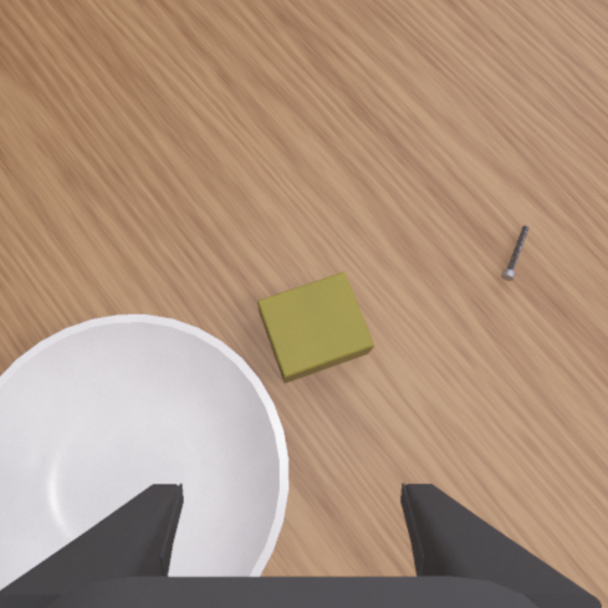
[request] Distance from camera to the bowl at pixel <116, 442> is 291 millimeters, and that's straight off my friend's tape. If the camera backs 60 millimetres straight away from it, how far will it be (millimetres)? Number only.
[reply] 351
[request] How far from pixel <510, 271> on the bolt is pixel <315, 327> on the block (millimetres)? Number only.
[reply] 120
